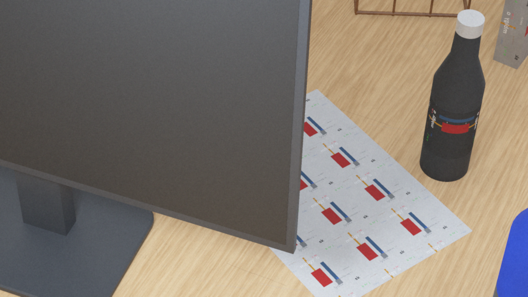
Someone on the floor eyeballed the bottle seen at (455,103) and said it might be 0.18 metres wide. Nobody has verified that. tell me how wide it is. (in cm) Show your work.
Depth: about 139.2 cm
Edge pixels: (431, 91), (482, 99)
Apparent size = sqrt((482 - 431)^2 + (99 - 91)^2) = 52 px
Focal length: about 1210 px
Physical size = depth * apparent size / focal length = 139.2 * 52 / 1210 = 6.0 cm
